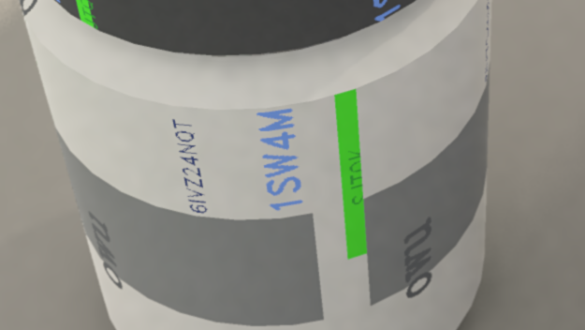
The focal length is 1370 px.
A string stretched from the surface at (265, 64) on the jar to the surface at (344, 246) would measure 0.036 m.
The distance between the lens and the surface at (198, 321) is 0.22 m.
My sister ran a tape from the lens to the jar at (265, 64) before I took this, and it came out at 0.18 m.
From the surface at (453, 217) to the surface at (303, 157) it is 0.038 m.
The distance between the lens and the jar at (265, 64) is 0.18 m.
